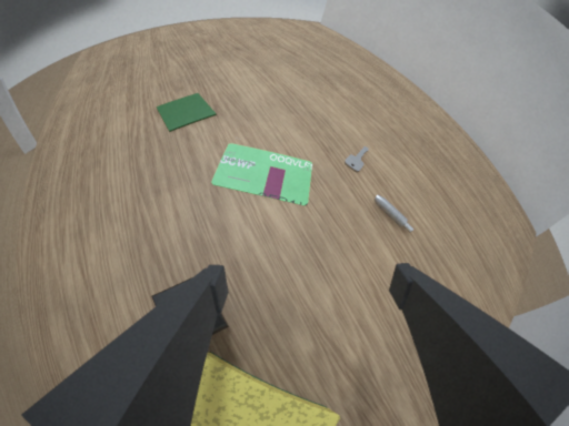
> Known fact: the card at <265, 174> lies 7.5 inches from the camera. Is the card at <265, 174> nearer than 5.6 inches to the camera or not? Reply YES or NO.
NO
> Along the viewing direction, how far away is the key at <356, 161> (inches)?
8.6
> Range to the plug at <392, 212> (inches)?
7.4
